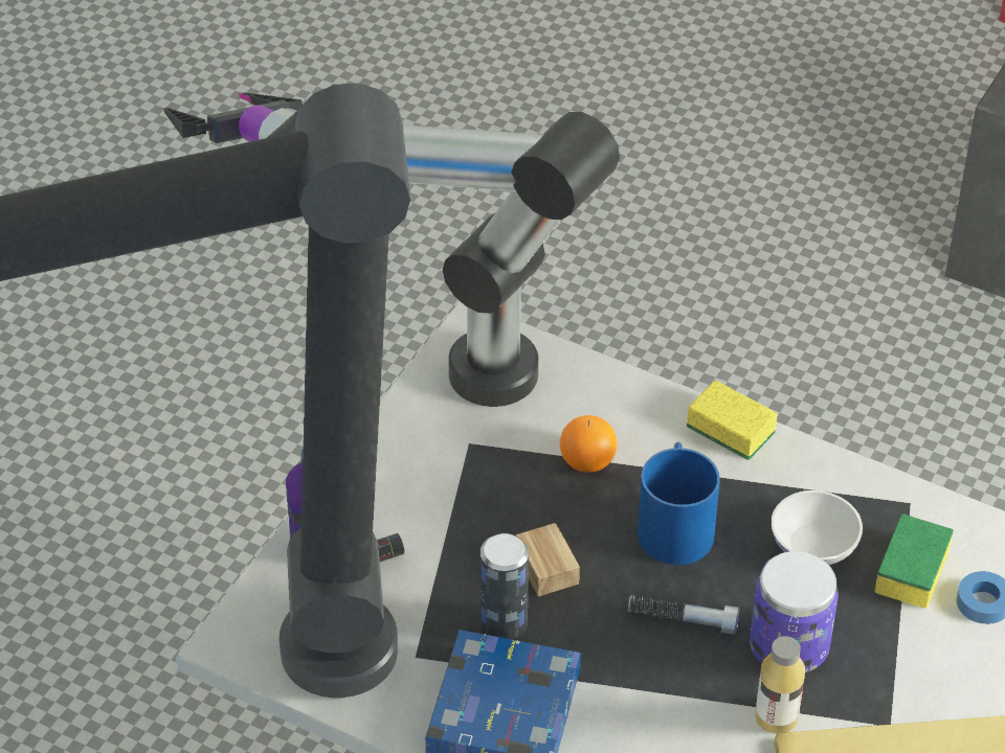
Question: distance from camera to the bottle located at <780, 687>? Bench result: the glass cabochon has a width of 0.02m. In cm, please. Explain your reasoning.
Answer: Real span ≈ 4.7 cm
Endpoints: (759, 681), (802, 688)
Span in pixels = √((802 - 759)² + (688 - 681)²) = 44 px
Focal length ≈ 2580 px
Distance from the camera = focal length × real span / span in pixels = 2580 × 4.7 / 44 = 275.6 cm
